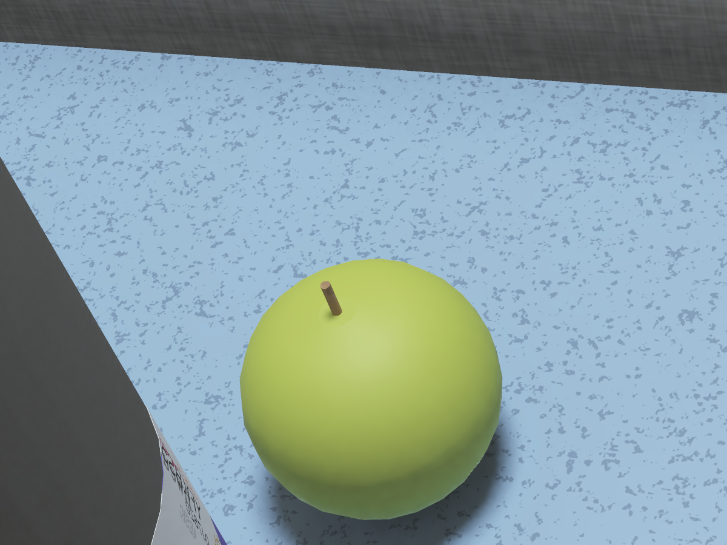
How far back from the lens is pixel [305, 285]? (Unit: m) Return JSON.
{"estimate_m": 0.489}
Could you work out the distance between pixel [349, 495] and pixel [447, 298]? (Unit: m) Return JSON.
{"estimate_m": 0.054}
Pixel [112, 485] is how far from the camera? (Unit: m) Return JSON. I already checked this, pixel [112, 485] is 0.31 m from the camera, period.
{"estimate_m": 0.31}
